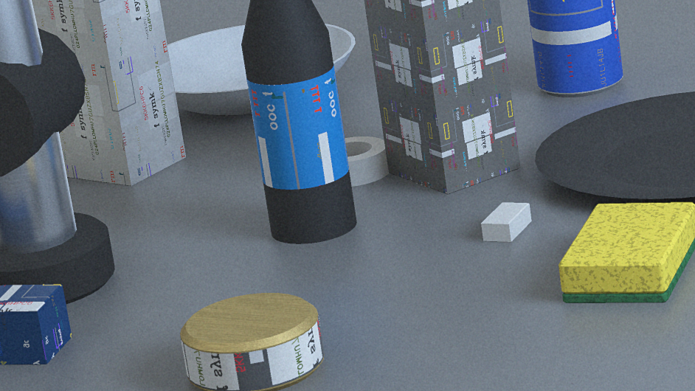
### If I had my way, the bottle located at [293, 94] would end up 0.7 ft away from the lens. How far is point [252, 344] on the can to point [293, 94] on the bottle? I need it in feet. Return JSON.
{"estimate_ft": 0.9}

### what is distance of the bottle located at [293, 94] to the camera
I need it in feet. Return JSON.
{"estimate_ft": 6.1}

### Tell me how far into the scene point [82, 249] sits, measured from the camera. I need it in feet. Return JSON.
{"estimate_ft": 6.1}

